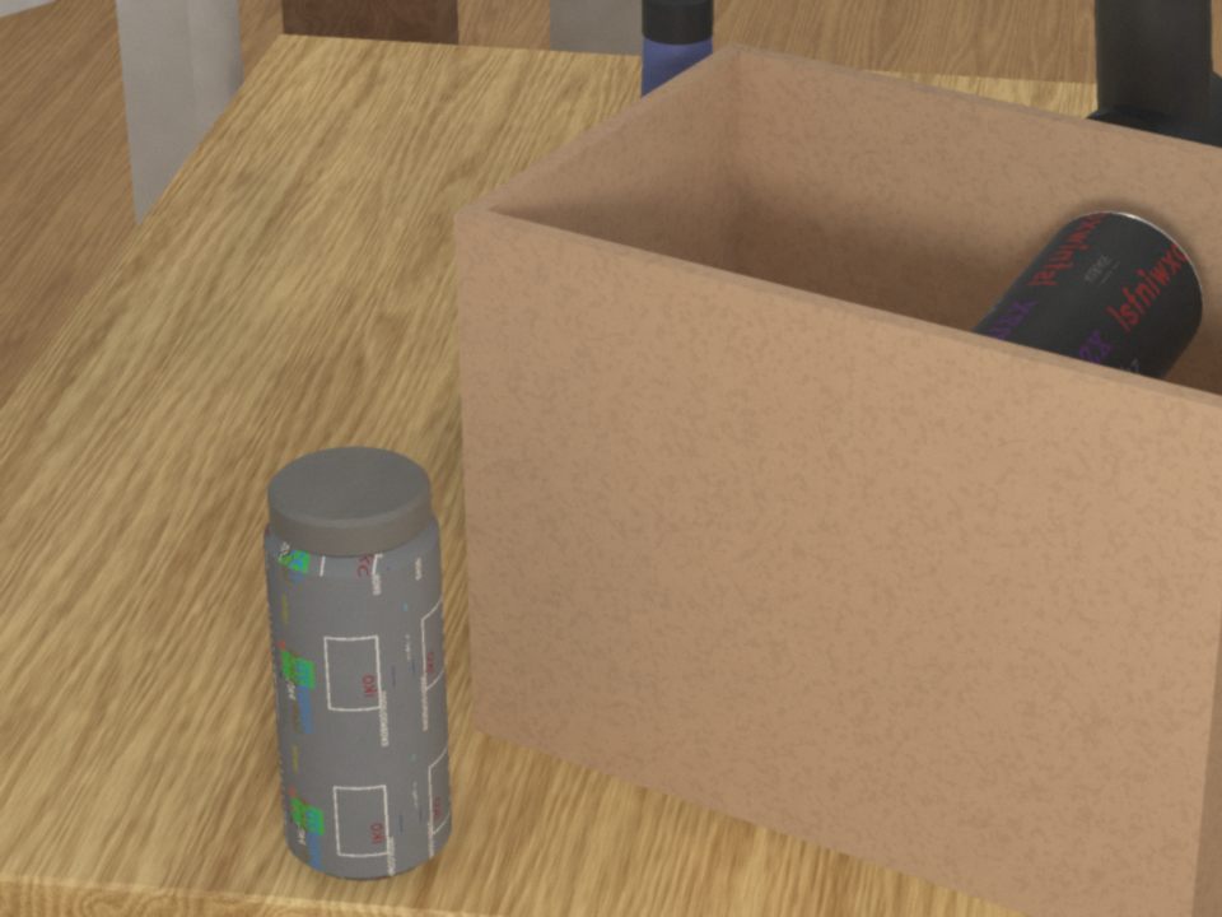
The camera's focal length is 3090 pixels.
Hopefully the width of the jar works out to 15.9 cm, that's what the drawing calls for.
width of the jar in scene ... 6 cm
